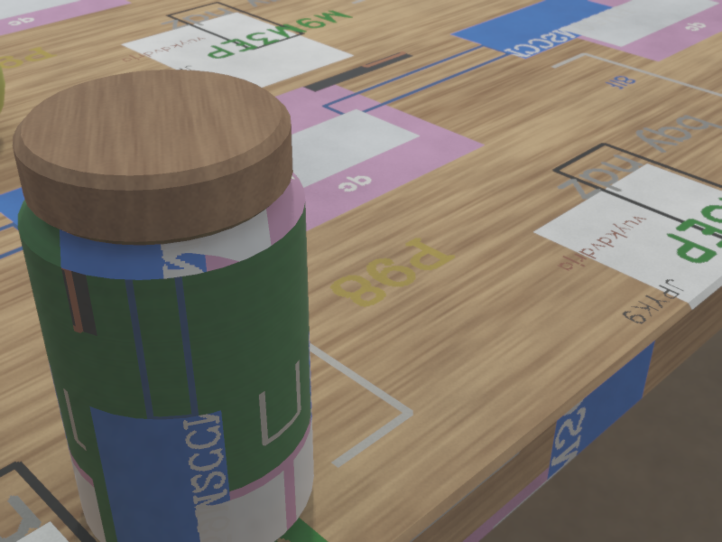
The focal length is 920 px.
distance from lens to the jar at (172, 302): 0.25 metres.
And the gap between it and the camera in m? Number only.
0.25
